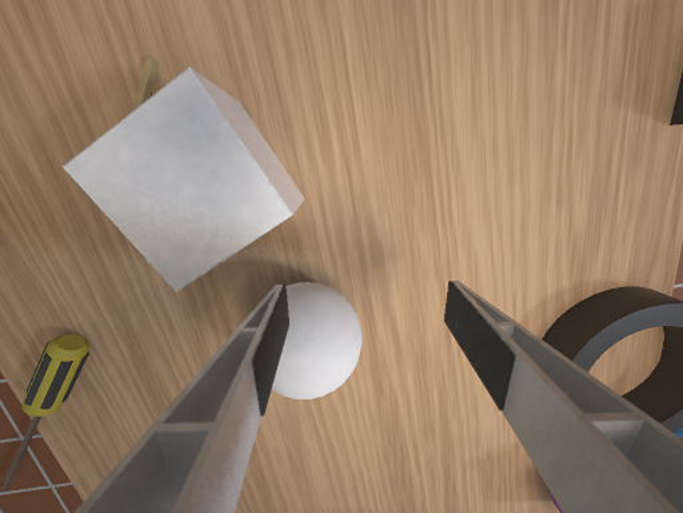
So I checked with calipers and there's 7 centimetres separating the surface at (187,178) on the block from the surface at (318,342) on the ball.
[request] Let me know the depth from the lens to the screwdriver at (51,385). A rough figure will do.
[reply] 14 centimetres.
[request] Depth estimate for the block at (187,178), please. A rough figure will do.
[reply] 9 centimetres.
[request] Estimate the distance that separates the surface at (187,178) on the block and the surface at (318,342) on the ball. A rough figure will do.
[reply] 7 centimetres.
